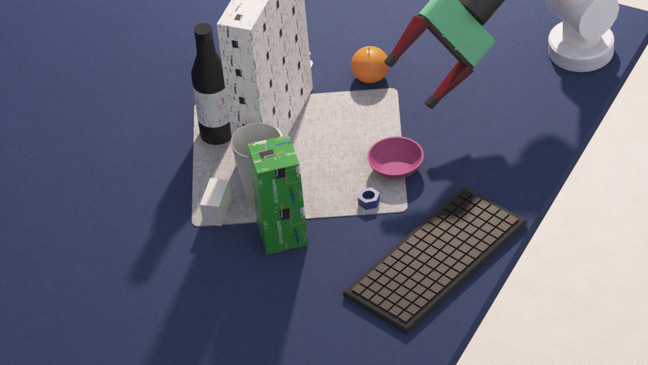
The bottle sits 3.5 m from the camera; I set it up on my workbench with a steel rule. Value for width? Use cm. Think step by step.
Depth = 350.0 cm (your figure)
Edge pixels: (193, 86), (224, 82)
Span in the image = √((224 - 193)² + (86 - 82)²) = 31 px
Focal length ≈ 2080 px
Real span = depth × span in the image / focal length = 350.0 × 31 / 2080 = 5.2 cm
